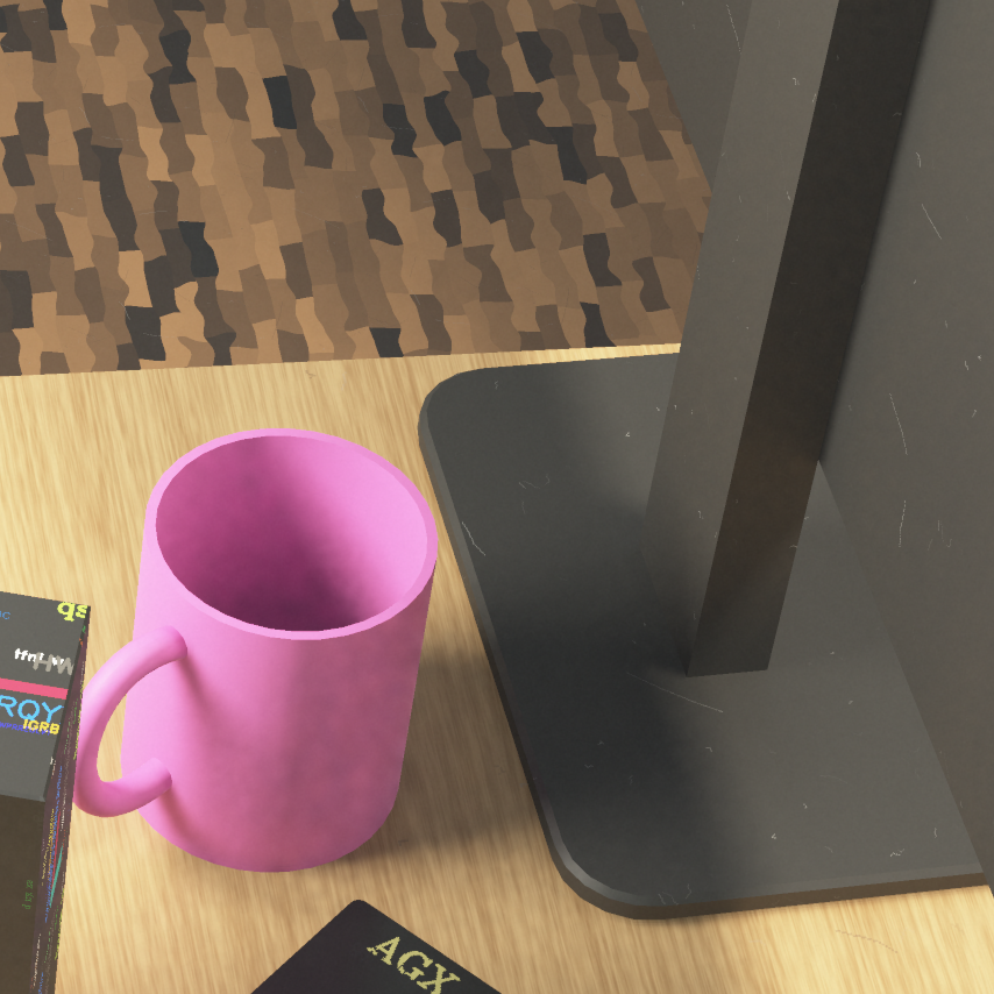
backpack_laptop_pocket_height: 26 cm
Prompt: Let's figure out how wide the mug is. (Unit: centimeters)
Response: approximately 8 cm

